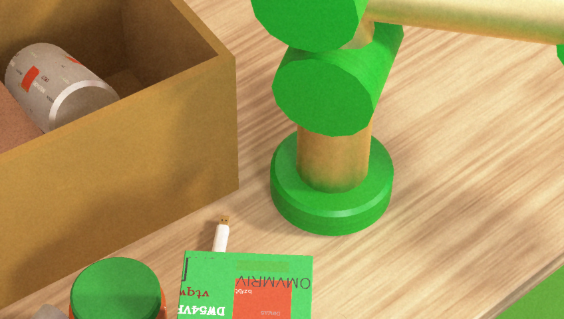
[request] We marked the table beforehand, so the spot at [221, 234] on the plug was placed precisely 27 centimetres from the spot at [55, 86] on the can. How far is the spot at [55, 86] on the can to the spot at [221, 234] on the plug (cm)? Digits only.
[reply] 27
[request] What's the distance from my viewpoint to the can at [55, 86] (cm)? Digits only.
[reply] 139.5
